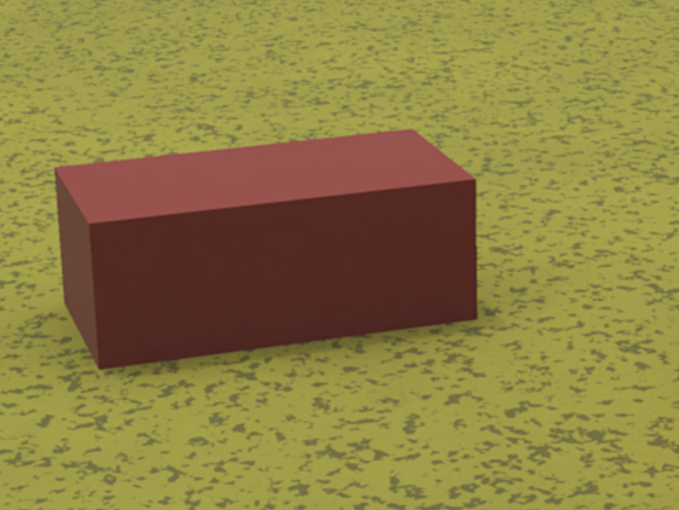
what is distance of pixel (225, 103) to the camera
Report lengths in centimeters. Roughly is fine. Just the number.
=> 50
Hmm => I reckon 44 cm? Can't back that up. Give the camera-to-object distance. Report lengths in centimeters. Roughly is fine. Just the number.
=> 50
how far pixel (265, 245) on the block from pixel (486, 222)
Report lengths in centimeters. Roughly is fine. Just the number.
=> 8
